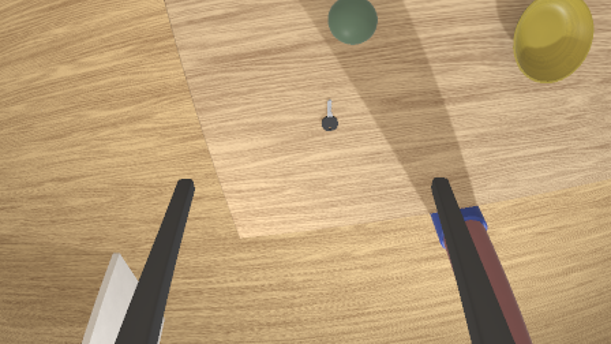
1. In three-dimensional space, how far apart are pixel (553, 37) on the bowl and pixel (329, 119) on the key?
About 13.2 inches.
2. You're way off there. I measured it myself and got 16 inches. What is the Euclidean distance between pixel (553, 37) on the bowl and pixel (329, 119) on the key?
It's 16 inches, as stated.
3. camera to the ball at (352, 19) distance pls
It's 19.6 inches away.
